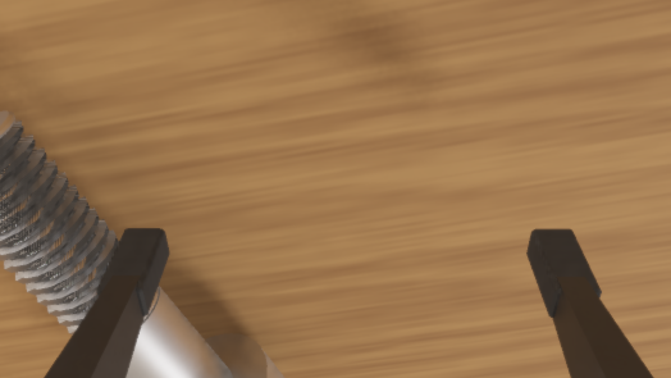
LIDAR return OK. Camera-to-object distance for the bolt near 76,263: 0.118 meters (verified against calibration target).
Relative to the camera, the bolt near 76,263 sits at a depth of 0.118 meters.
